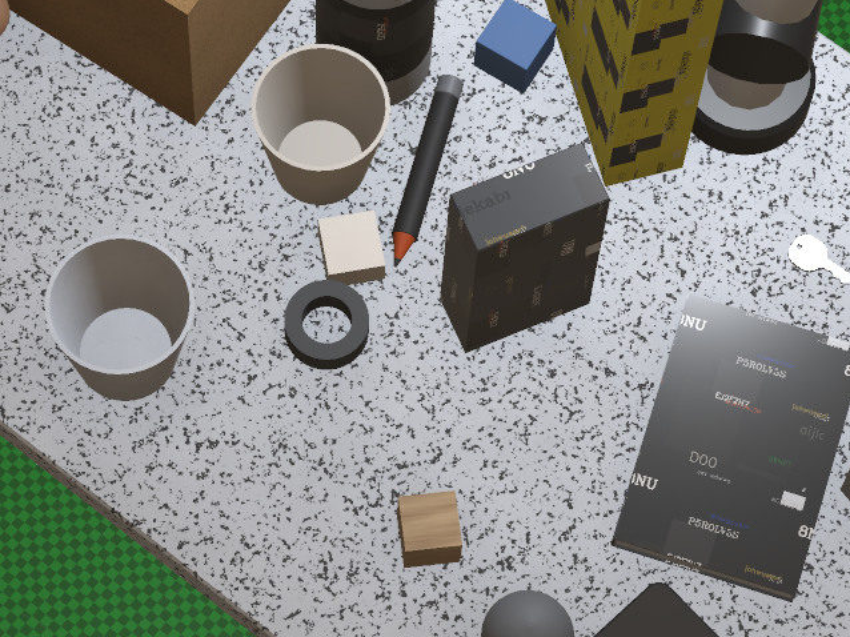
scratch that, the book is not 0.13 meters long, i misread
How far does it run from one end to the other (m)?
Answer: 0.17
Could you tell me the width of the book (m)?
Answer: 0.12
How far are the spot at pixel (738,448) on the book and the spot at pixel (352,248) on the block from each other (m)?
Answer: 0.27
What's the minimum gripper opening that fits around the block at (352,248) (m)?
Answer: 0.04
